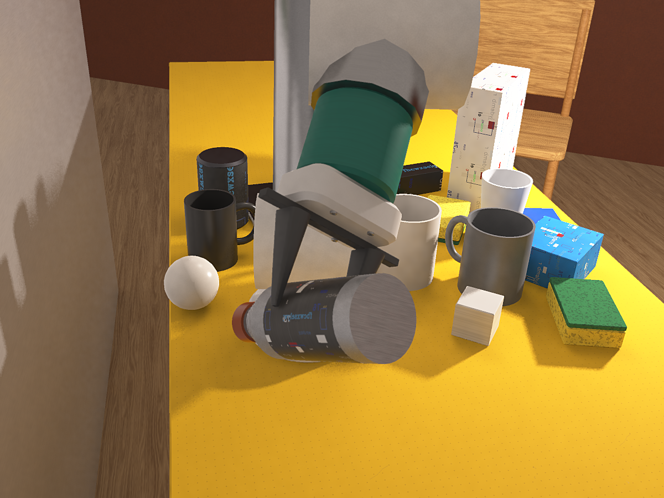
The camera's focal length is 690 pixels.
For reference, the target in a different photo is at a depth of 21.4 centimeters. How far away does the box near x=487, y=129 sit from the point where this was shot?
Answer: 105.7 centimeters
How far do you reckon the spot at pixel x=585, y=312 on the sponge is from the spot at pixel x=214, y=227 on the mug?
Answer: 47.7 centimeters
